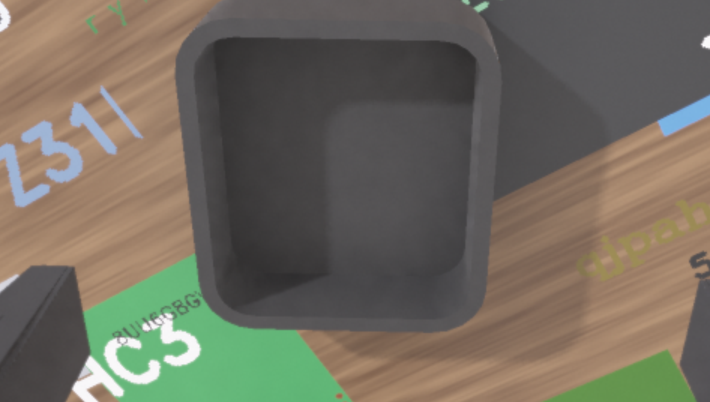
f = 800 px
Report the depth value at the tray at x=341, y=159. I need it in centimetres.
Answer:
About 26.6 centimeters.
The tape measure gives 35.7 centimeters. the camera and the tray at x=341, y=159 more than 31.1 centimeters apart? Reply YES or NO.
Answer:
YES.
